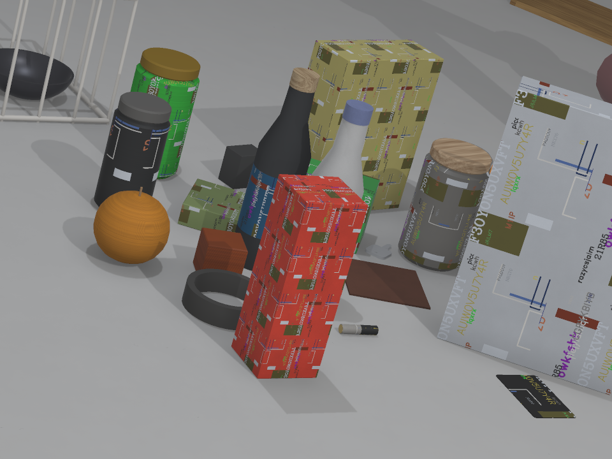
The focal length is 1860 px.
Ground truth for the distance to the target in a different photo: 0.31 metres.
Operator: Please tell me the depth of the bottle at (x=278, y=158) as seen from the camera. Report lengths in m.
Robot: 2.03
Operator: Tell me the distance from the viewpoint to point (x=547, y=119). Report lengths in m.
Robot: 1.94
